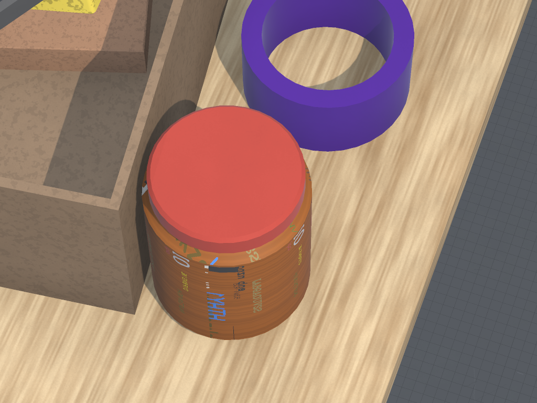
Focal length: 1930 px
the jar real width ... 87 millimeters
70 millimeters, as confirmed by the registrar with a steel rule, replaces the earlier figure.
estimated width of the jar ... 70 millimeters
